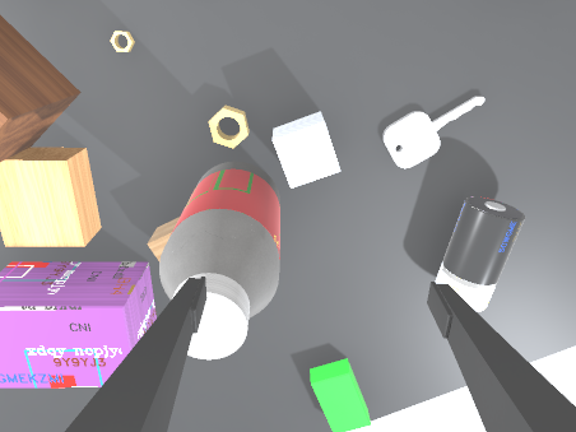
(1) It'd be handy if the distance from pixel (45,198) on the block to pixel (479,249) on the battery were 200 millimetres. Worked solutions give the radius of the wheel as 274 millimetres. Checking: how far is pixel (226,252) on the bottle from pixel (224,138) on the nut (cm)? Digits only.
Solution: 9.3
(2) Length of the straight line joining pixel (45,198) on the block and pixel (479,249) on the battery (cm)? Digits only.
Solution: 24
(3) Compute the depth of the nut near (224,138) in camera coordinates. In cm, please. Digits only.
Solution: 24.9
